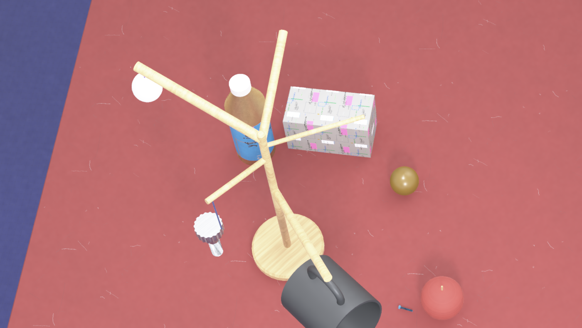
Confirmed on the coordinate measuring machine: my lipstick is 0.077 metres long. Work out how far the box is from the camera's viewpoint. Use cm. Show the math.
Actual size ≈ 13.9 cm
Edges: (284, 116), (375, 126)
Size in the image = √((375 - 284)² + (126 - 116)²) = 92 px
Focal length ≈ 1280 px
Distance from the camera = focal length × actual size / size in the image = 1280 × 13.9 / 92 = 193.4 cm
